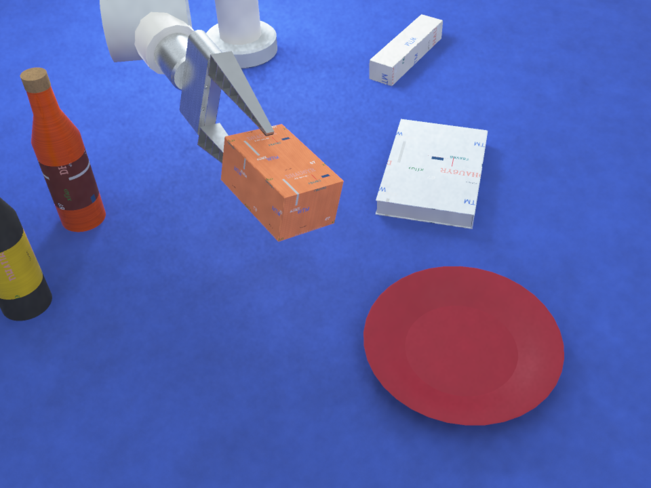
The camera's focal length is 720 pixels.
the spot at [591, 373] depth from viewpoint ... 82.9 cm
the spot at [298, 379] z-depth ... 83.7 cm
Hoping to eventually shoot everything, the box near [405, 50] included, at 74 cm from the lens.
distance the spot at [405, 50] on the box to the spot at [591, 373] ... 69.7 cm
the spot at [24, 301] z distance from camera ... 89.4 cm
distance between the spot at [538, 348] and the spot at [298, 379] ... 28.4 cm
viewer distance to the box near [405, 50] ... 128.8 cm
